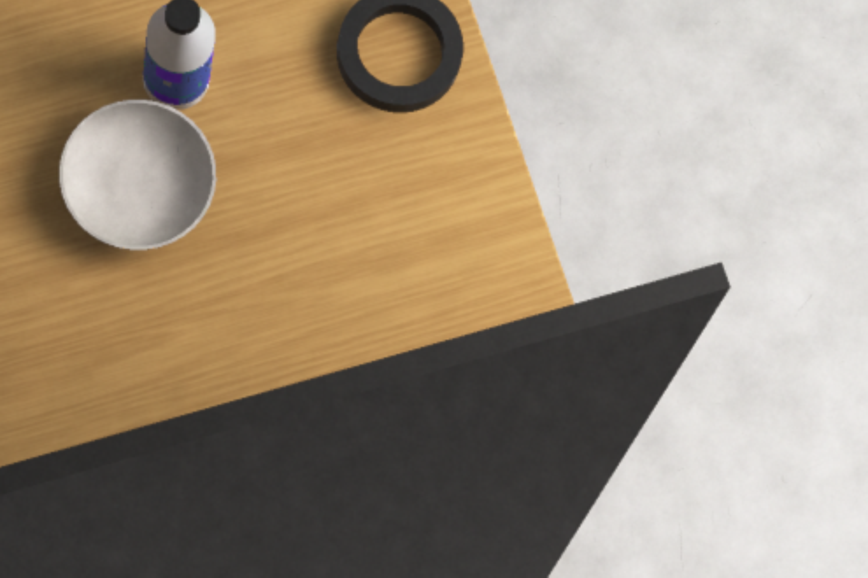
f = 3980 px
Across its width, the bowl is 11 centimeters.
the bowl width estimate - 11 centimeters
